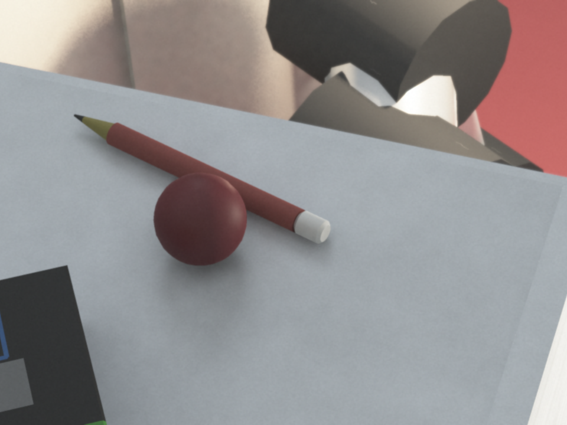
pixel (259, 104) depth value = 132.3 cm.
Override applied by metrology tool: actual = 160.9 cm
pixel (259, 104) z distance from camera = 160.9 cm.
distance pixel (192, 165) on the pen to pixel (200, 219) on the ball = 5 cm.
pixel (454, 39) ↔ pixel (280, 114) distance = 35.7 cm.
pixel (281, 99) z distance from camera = 161.3 cm.
